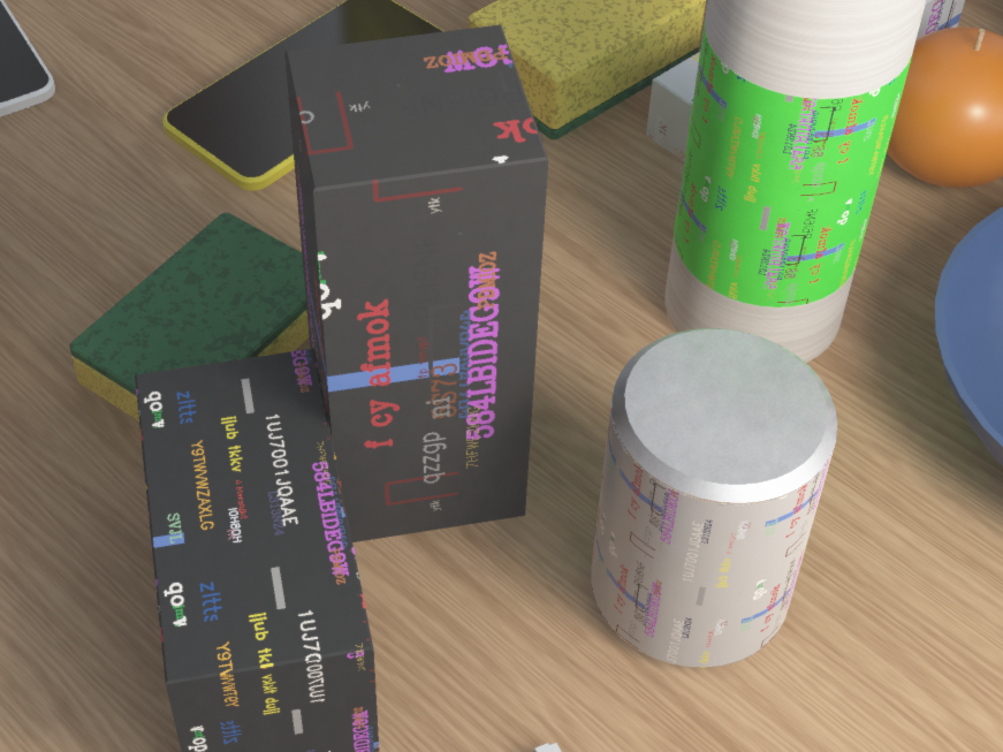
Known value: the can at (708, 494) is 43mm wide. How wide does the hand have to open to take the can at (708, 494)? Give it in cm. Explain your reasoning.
Physical size: about 4.3 cm (your figure)
Answer: 4.3 cm
